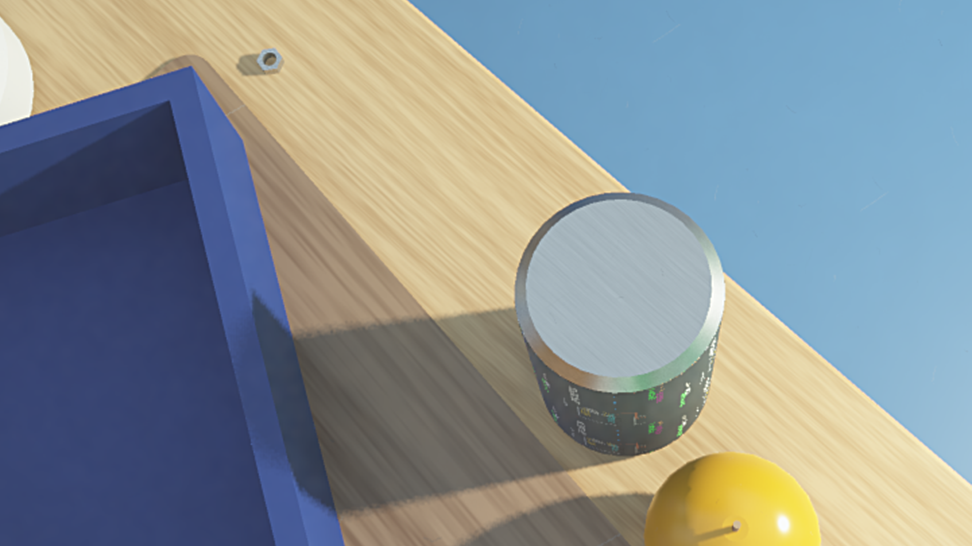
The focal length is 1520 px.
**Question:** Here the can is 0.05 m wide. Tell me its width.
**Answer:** 0.05 m.

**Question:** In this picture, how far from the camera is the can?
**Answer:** About 0.37 m.

